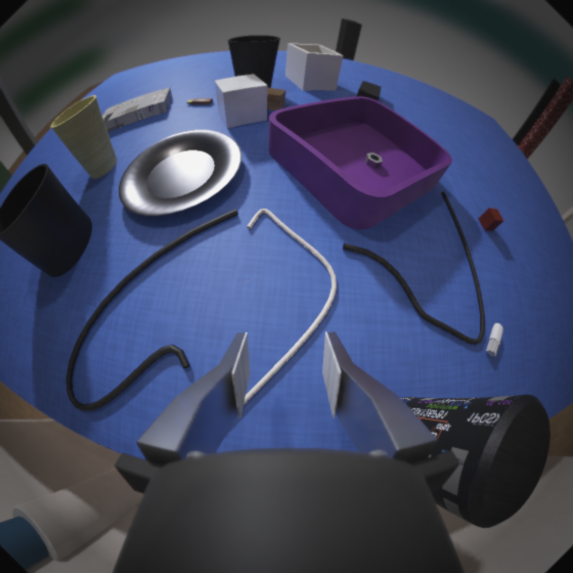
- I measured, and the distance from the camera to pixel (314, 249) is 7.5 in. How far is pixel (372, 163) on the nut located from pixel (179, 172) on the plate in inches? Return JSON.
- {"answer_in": 8.4}
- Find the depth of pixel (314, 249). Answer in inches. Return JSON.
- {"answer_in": 7.5}
